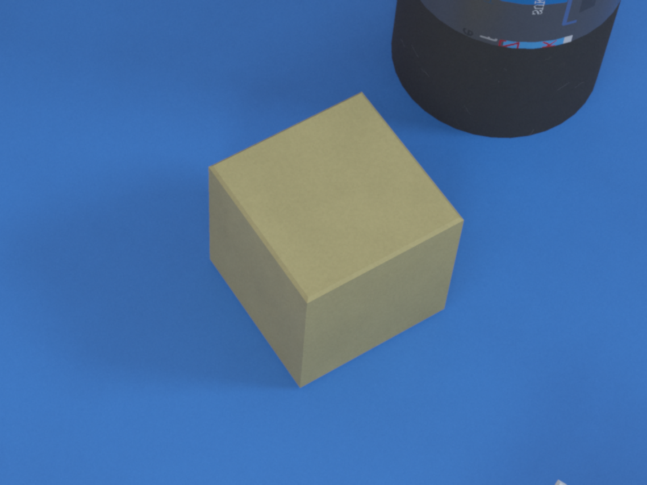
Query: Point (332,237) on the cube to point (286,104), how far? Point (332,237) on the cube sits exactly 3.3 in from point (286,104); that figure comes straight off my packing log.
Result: 3.3 in.
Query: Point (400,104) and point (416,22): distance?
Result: 1.2 in.
